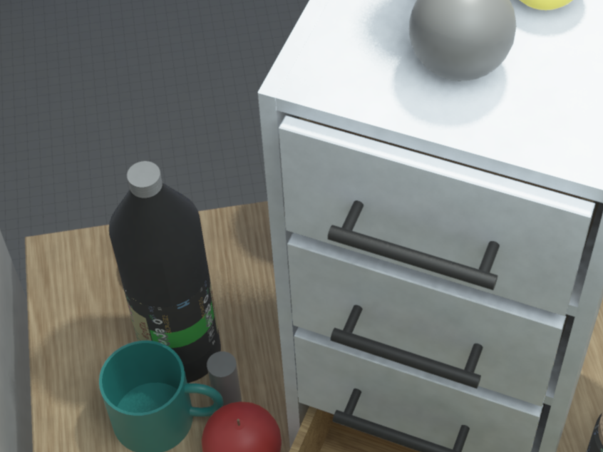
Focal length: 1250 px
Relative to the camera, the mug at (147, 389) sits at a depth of 1354 millimetres.
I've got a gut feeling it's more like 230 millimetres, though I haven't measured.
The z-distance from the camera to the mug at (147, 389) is 1354 millimetres.
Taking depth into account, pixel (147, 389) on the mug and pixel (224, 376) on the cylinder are 122 millimetres apart.
